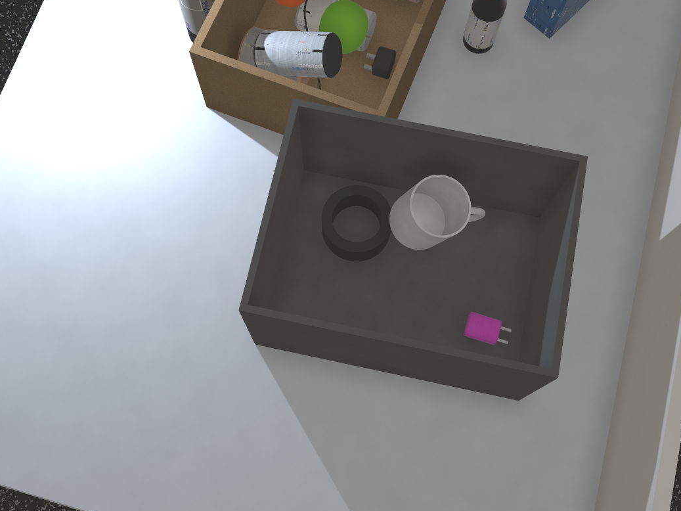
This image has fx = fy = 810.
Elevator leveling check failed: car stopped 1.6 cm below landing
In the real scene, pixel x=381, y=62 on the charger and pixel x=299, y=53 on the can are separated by 17.9 cm, point to point.
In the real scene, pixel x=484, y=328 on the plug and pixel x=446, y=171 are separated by 23.9 cm, point to point.
